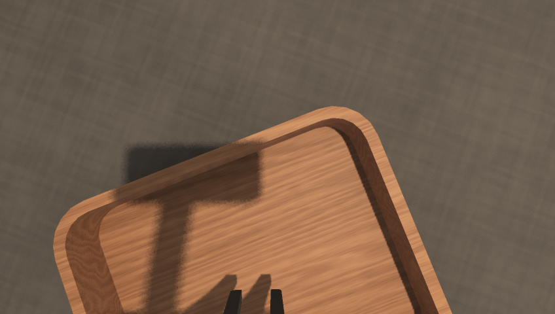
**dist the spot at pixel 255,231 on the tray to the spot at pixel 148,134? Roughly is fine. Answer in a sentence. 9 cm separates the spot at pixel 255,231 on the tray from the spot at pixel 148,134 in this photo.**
The 3D distance between the spot at pixel 255,231 on the tray and the spot at pixel 148,134 comes to 9 cm.

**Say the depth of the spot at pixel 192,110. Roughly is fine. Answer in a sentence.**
Measured from the camera, the spot at pixel 192,110 is 19 cm away.

